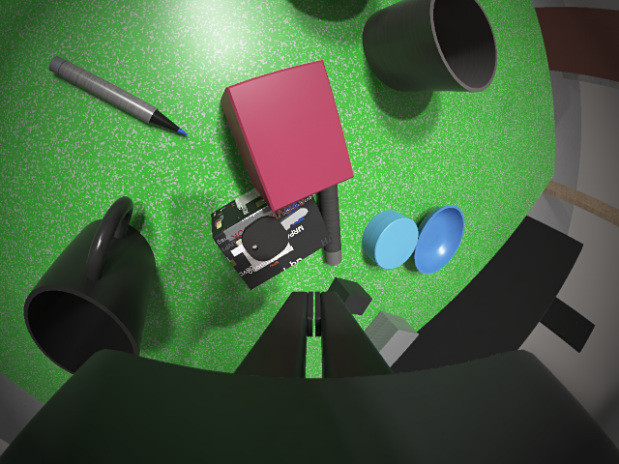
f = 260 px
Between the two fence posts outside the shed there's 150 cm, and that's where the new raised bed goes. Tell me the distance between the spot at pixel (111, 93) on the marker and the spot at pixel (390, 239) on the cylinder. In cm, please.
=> They're about 25.5 cm apart.
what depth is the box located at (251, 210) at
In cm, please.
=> About 15.8 cm from the camera.
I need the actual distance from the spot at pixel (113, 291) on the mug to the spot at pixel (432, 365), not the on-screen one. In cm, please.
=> It comes to 59.3 cm.
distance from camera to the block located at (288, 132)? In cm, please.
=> It's 11.7 cm away.
